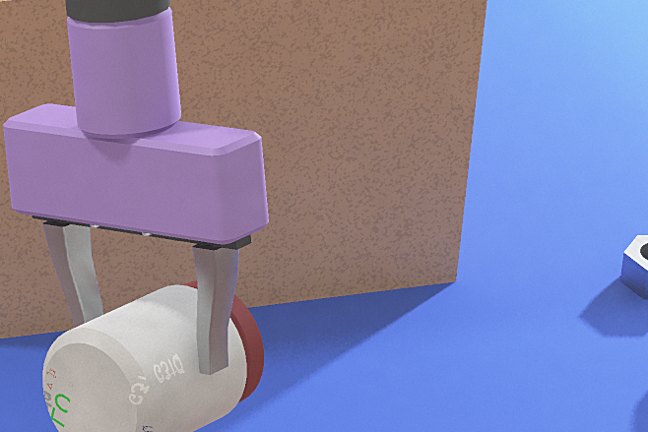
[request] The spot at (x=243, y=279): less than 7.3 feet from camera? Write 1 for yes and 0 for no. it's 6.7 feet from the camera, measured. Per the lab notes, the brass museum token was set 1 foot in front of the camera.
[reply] 1
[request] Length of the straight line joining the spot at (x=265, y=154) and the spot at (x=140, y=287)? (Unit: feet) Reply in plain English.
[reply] The distance from the spot at (x=265, y=154) to the spot at (x=140, y=287) is 0.3 feet.
